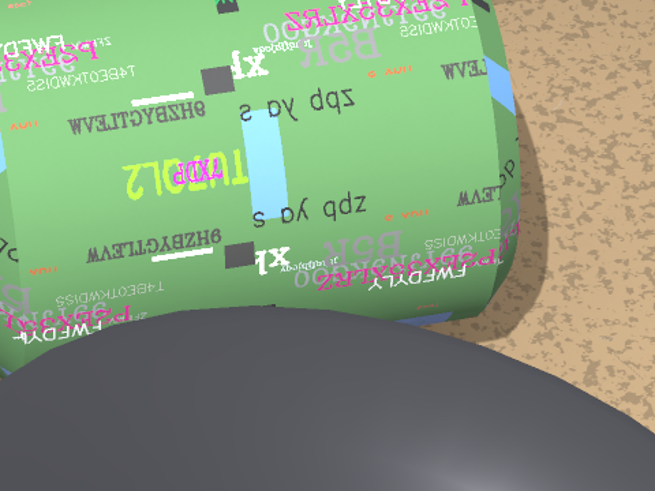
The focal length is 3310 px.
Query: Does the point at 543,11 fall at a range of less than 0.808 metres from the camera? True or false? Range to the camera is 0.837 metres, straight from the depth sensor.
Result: false
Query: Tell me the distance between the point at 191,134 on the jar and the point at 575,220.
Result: 0.134 metres
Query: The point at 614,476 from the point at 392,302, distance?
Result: 0.064 metres
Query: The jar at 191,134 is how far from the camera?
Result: 0.676 metres
